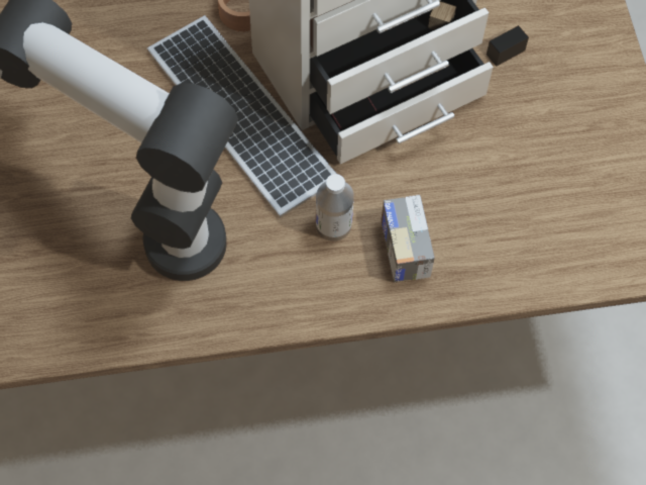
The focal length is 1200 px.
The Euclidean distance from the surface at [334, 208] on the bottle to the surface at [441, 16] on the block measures 0.41 meters.
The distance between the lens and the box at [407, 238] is 2.01 meters.
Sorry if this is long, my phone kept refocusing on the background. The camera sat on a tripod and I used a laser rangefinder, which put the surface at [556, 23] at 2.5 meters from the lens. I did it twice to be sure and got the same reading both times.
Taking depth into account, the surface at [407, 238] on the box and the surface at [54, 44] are 0.71 meters apart.
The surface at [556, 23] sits 2.5 meters from the camera.
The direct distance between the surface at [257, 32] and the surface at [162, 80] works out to 0.23 meters.
